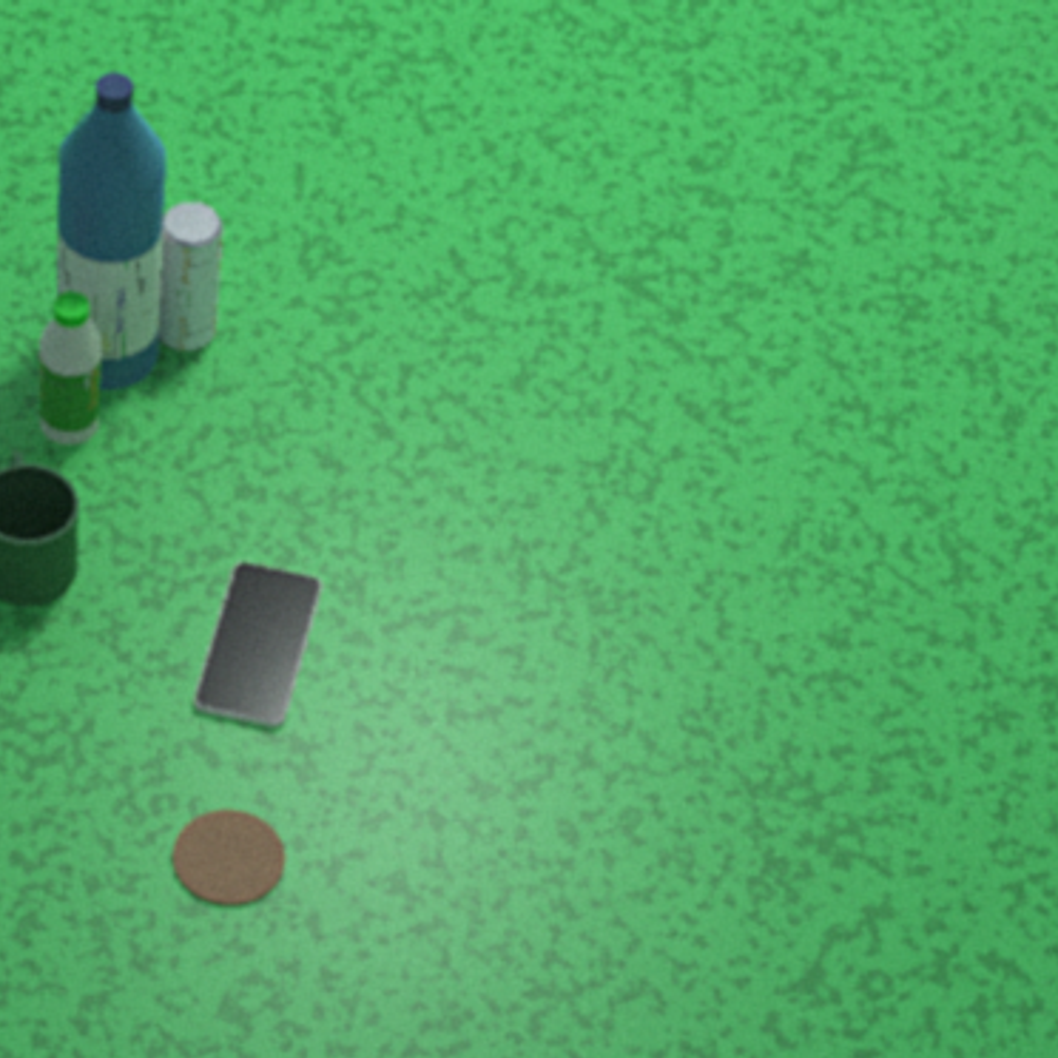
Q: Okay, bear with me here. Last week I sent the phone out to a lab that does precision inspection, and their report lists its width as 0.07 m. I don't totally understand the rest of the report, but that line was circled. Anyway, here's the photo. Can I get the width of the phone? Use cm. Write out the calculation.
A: Actual span ~ 7.0 cm (from the question)
Answer: 7.0 cm
